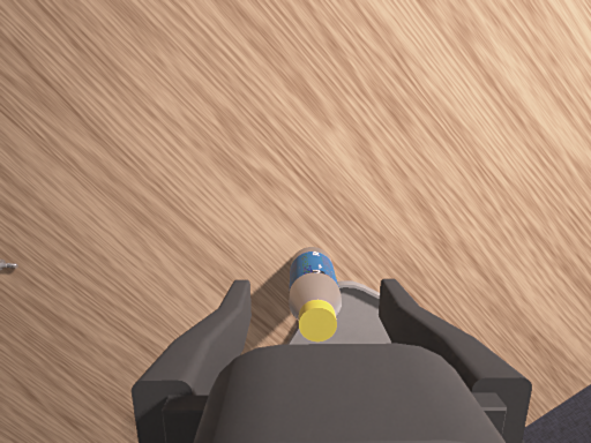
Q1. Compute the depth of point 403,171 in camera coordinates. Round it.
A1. 35cm

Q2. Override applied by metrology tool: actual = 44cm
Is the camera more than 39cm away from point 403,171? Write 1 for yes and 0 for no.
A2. 1

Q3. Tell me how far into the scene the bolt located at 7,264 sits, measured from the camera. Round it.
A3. 46cm

